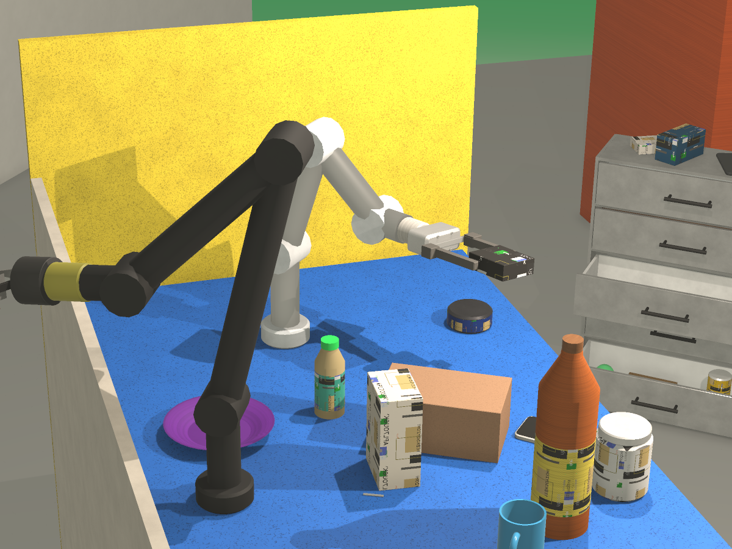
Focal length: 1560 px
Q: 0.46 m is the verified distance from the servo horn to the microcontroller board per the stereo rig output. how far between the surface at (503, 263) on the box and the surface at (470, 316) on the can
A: 0.36 m
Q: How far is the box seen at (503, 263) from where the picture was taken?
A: 2.53 m
